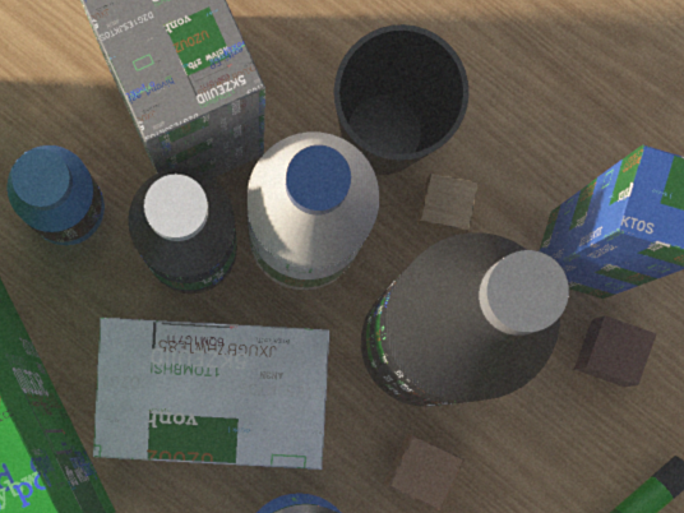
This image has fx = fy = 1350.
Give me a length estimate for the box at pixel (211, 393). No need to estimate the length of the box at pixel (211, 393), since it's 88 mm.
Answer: According to the information above, 88 mm.
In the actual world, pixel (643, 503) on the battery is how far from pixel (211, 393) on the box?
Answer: I get 188 mm.
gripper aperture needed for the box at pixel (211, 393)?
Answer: 54 mm
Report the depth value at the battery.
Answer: The depth is 560 mm.
